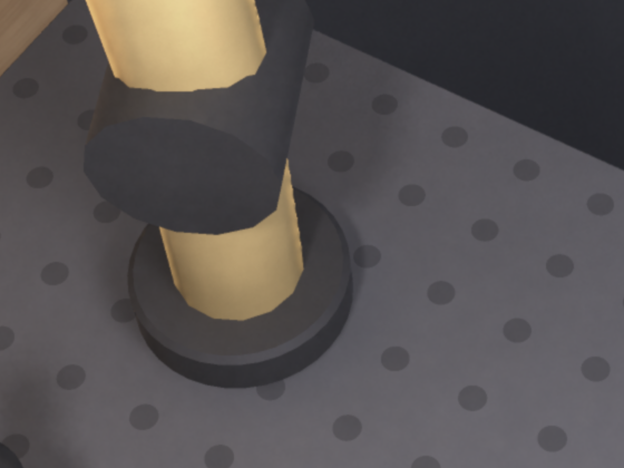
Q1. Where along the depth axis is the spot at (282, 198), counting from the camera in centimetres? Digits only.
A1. 99.3

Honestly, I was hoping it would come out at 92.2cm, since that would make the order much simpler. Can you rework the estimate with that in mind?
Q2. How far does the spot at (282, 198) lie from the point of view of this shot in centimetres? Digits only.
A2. 99.3

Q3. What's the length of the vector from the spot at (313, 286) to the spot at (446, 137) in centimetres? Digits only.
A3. 15.8

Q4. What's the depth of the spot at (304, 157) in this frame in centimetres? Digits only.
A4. 115.9

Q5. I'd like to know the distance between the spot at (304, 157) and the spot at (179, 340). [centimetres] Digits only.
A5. 17

